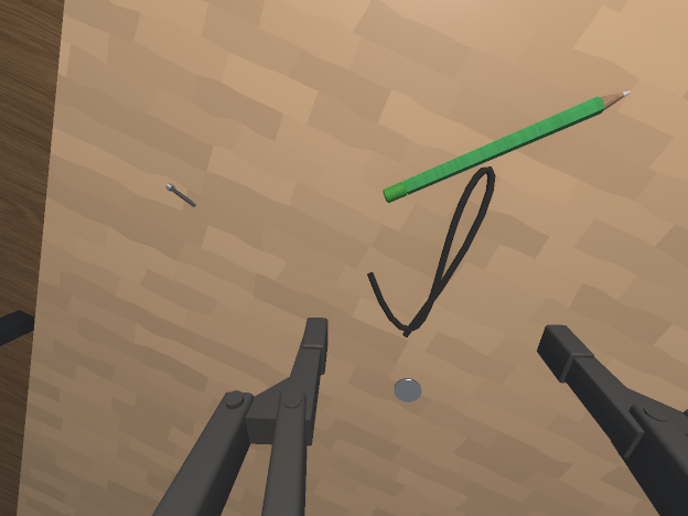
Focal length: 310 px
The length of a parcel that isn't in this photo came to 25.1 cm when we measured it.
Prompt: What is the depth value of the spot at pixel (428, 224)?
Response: 19.4 cm

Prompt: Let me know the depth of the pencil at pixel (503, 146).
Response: 16.8 cm

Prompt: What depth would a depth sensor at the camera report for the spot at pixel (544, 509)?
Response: 24.8 cm

